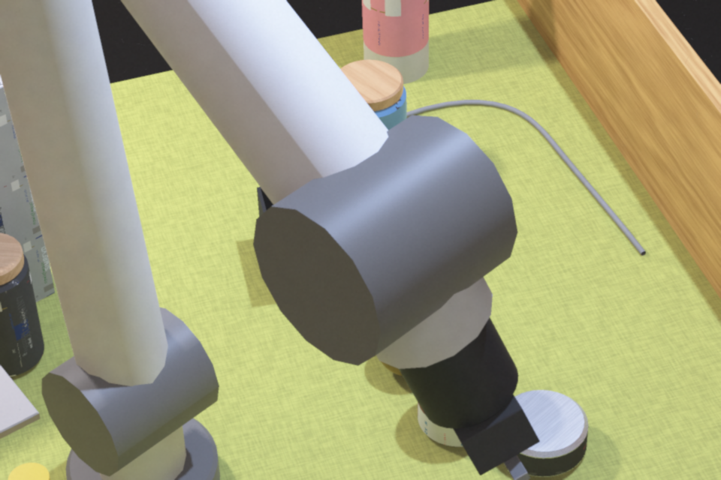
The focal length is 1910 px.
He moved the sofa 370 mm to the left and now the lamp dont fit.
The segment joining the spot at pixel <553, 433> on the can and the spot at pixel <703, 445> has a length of 147 mm.
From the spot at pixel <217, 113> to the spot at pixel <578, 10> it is 1055 mm.
